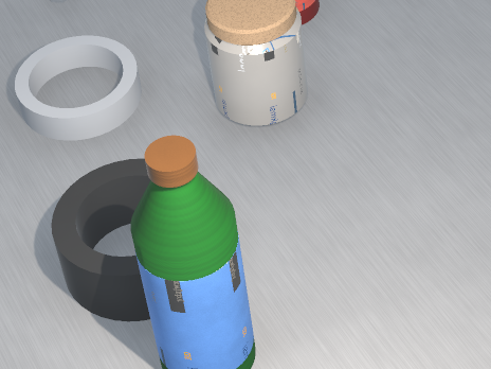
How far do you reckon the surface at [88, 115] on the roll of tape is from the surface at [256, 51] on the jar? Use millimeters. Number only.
146
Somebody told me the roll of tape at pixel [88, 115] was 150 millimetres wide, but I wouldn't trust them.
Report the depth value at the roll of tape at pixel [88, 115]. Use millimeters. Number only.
1125
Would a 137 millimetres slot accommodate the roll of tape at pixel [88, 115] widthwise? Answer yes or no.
Yes
